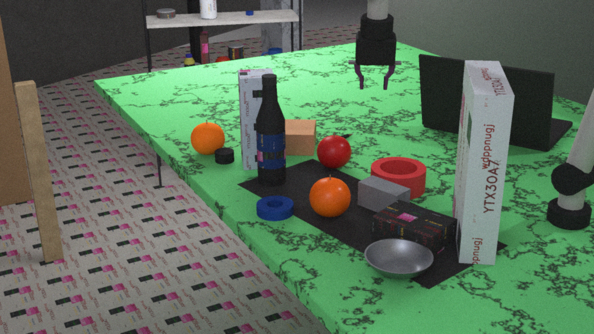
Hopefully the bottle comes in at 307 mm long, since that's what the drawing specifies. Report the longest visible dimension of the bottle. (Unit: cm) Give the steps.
Distance ≈ 143.5 cm
Opposite edges: (268, 73), (272, 186)
Apparent span = √((272 - 268)² + (186 - 73)²) = 113 px
Focal length ≈ 710 px
Physical span = distance · apparent span / focal length = 143.5 · 113 / 710 = 22.8 cm
